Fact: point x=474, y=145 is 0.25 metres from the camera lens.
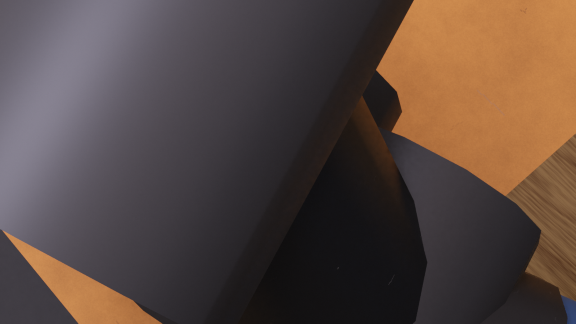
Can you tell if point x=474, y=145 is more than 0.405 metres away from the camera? no
